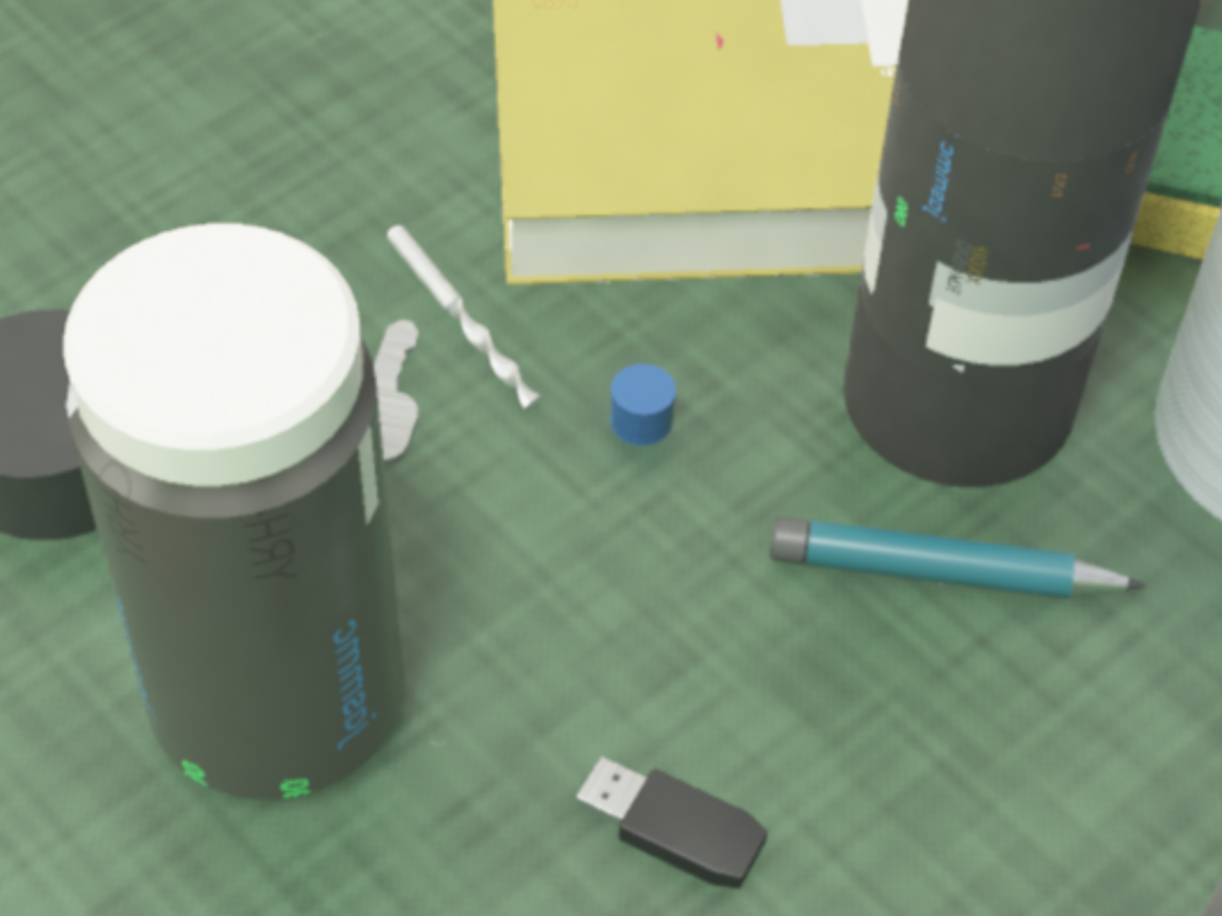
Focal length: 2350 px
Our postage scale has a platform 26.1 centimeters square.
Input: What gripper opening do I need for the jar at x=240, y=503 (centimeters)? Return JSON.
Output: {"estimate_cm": 5.7}
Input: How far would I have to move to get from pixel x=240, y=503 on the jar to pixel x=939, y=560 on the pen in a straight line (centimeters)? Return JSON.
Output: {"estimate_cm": 19.5}
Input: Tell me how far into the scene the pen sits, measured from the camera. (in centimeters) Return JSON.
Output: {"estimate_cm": 56.4}
